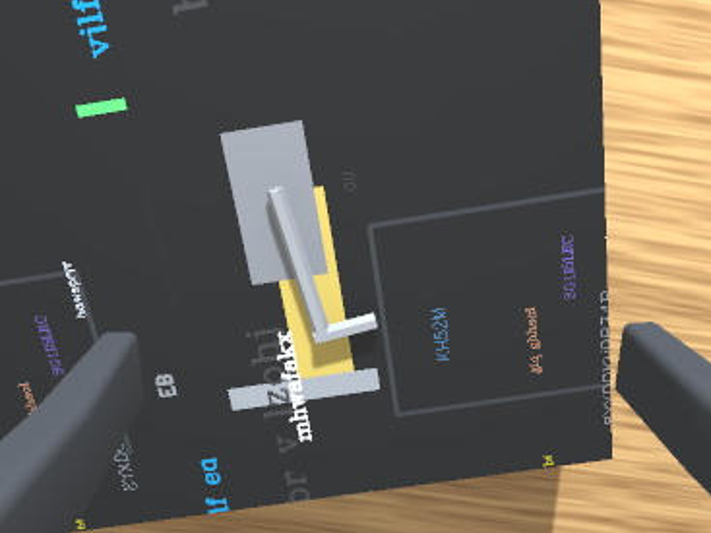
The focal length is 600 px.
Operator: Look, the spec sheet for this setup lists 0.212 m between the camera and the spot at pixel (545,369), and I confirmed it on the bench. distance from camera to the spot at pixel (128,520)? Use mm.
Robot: The depth is 226 millimeters.
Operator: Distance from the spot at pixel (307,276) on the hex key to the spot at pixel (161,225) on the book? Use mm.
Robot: It comes to 49 millimeters.
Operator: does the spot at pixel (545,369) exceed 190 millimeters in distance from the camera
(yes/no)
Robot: yes
